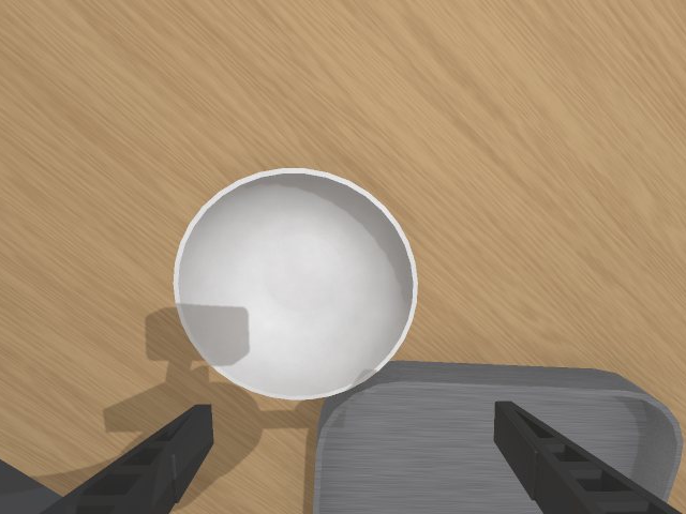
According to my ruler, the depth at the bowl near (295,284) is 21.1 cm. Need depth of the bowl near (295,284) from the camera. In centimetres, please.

21.1 cm

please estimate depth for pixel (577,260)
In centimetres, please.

Approx. 21.5 cm

